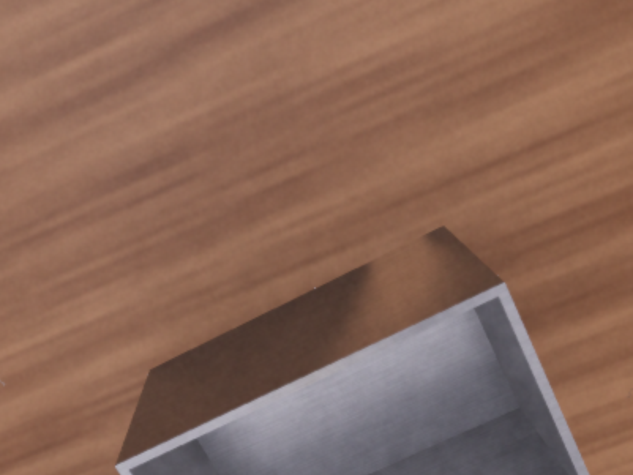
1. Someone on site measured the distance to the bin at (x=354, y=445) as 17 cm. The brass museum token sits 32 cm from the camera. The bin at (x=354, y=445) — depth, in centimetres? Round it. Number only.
17
